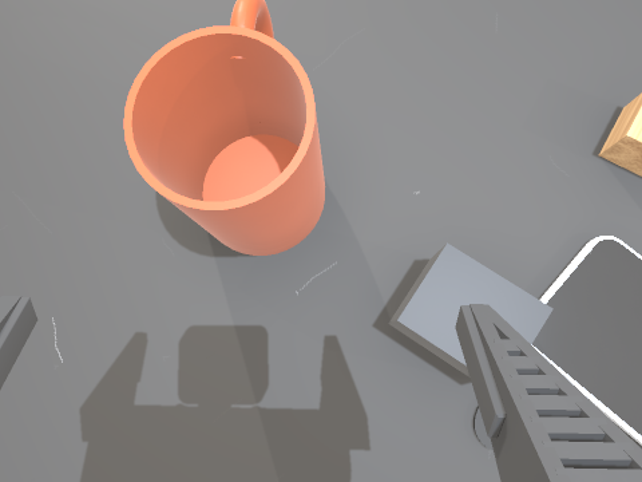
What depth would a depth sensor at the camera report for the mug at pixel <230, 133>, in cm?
29.1

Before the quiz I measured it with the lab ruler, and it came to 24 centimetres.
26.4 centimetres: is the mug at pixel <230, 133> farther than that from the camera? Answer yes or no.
no

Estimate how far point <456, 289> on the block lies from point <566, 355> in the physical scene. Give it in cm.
6.3

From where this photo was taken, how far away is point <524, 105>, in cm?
25.1

